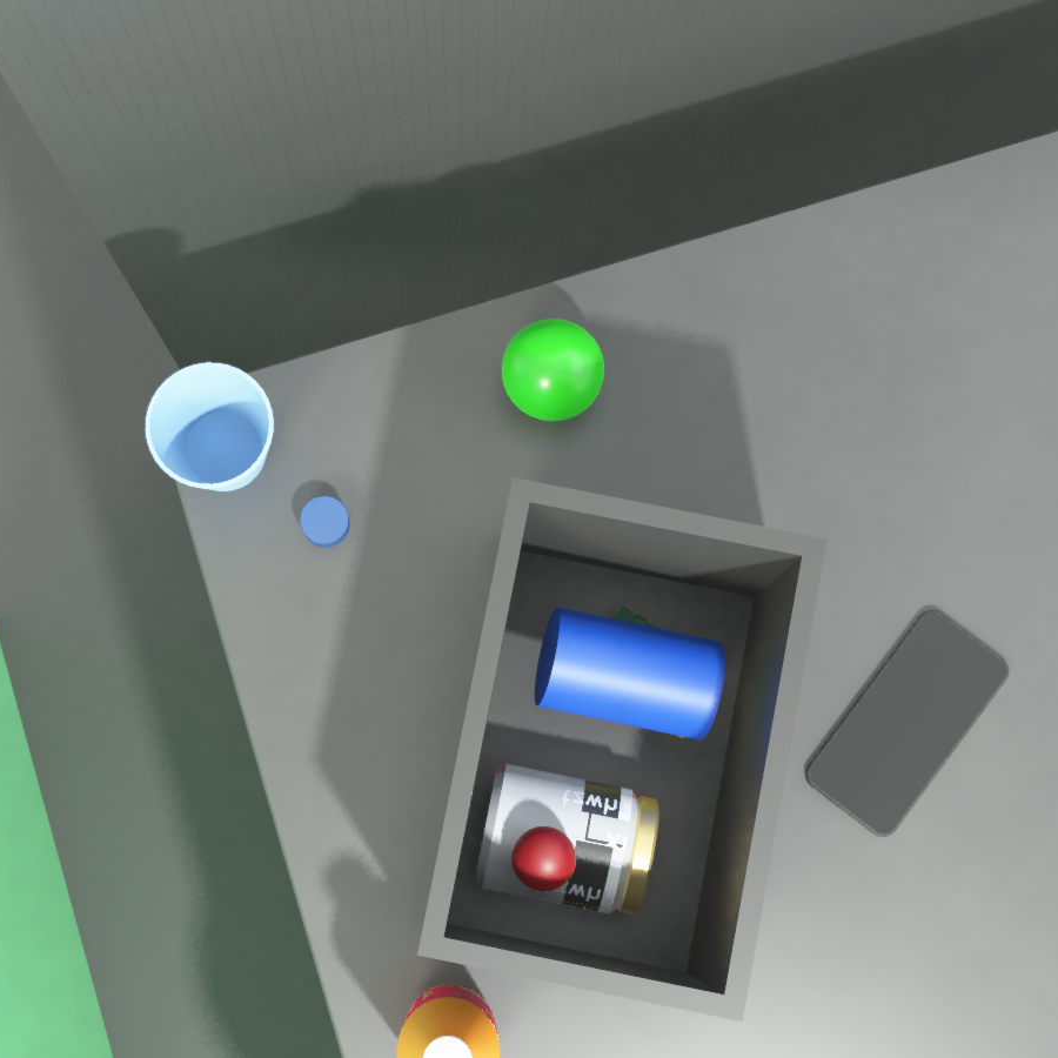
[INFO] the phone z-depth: 147 cm
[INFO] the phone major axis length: 16 cm
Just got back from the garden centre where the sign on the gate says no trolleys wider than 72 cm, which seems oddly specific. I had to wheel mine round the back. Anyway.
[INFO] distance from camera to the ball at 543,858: 134 cm
